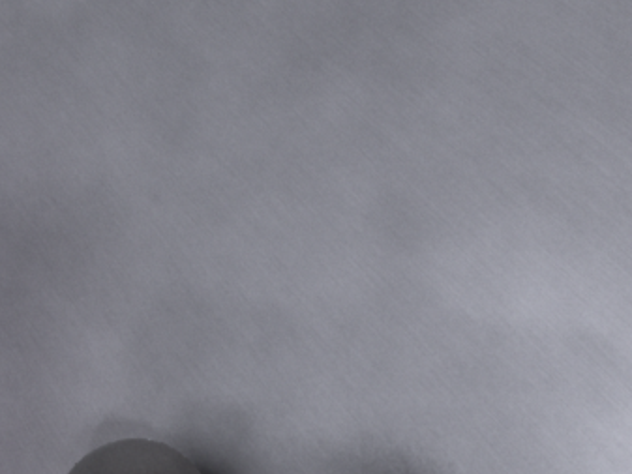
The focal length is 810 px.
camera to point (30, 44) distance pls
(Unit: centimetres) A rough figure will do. Approximately 28 centimetres.
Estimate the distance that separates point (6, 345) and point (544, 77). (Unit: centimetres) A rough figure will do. About 18 centimetres.
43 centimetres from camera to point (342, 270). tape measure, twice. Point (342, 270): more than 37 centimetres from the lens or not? Yes.
